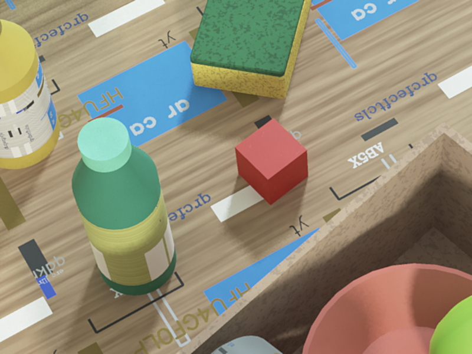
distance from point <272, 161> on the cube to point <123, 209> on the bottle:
0.14 m.
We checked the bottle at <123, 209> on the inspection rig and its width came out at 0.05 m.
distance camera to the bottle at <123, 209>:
0.79 m.
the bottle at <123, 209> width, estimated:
0.05 m.
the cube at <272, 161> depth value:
0.89 m.
